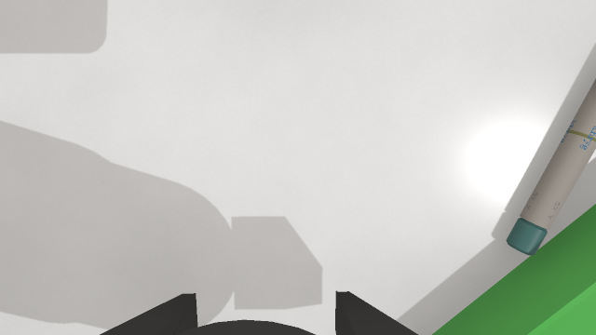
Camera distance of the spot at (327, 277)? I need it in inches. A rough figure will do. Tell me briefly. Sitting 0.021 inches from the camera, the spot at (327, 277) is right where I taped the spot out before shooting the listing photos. It looks closer to 6 inches, so I'd double-check that 0.021 inches.
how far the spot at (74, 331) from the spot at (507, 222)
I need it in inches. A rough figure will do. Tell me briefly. About 7 inches, straight-line.
